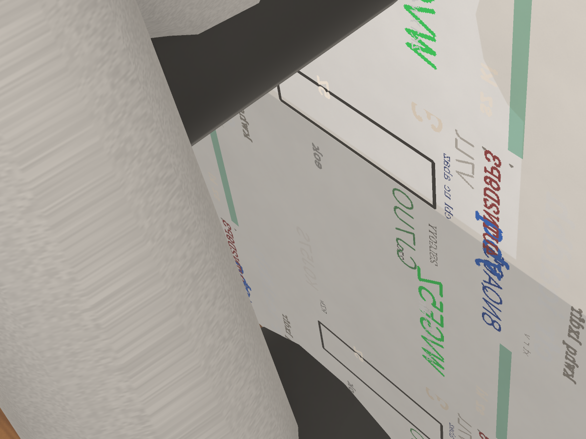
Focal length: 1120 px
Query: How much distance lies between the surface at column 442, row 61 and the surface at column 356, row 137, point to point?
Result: 150 millimetres
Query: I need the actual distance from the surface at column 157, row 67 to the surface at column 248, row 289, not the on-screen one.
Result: That's roughly 966 millimetres.
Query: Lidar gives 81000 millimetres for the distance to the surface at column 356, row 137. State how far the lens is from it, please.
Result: That 81000 millimetres doesn't fit this picture. I'd estimate 797 millimetres.
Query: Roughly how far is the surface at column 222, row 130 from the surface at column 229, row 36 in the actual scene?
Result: roughly 694 millimetres
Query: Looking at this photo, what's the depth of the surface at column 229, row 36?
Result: I'd estimate 291 millimetres.
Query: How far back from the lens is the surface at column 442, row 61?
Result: I'd estimate 657 millimetres.
